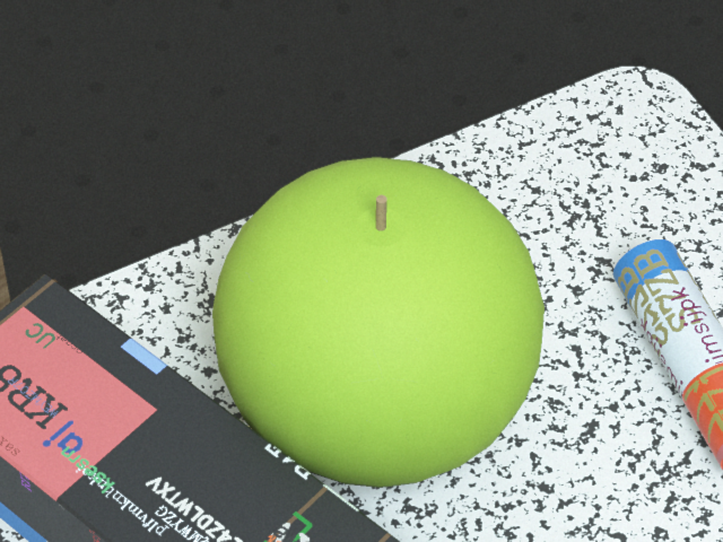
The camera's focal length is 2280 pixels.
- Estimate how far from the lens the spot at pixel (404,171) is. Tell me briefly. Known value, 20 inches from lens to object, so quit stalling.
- The distance from the camera to the spot at pixel (404,171) is 20 inches.
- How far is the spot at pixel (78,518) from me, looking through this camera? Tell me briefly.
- Relative to the camera, the spot at pixel (78,518) sits at a depth of 19 inches.
